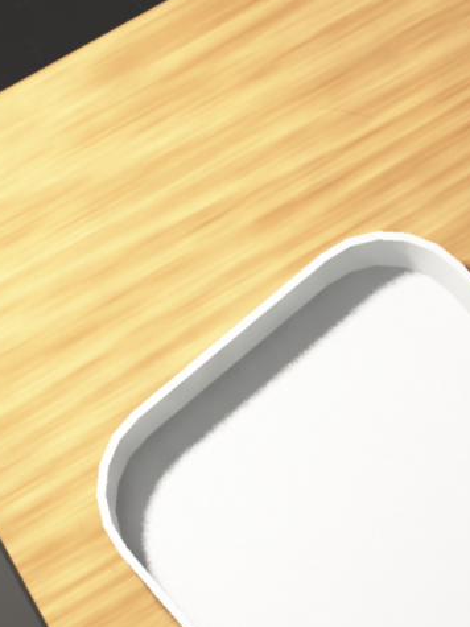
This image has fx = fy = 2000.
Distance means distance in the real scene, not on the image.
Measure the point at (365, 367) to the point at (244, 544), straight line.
10.3 cm
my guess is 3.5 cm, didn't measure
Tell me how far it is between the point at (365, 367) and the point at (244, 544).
10.3 cm
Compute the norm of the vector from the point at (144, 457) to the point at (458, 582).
16 cm
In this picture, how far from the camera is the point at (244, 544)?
93.6 cm
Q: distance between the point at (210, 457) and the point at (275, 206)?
12.9 cm
